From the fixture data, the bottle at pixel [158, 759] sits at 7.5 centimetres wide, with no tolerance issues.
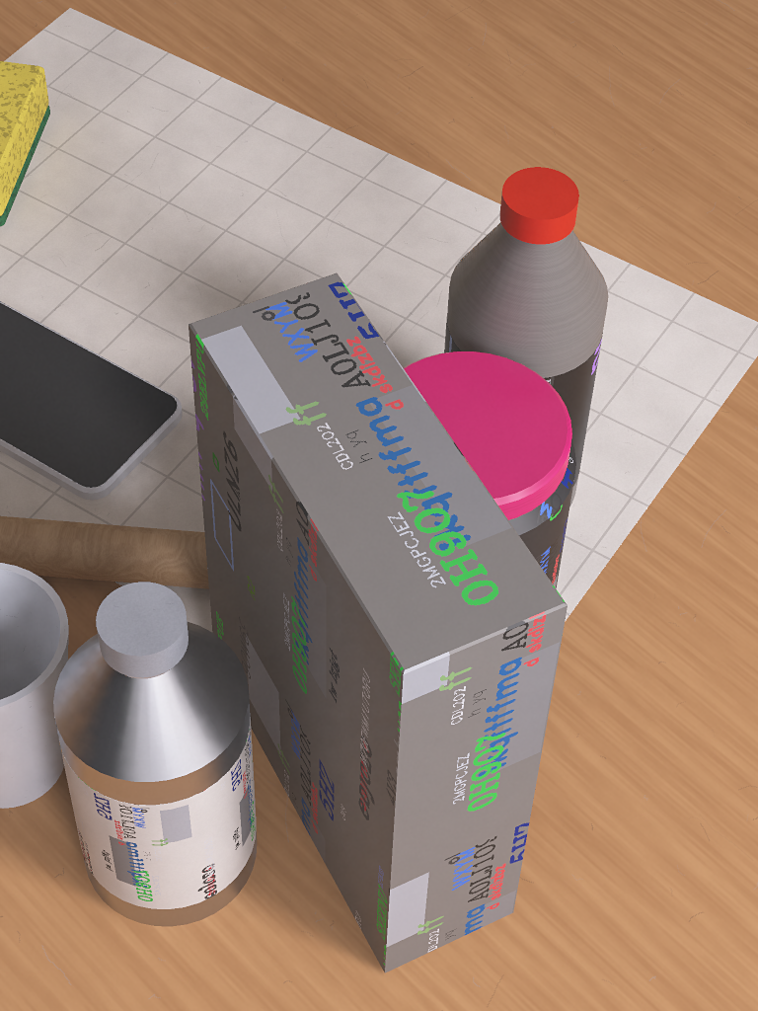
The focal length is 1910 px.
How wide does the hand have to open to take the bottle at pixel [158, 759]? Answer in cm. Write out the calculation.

Real size ≈ 7.5 cm (from the question)
No estimate is needed, so the answer is 7.5 cm.
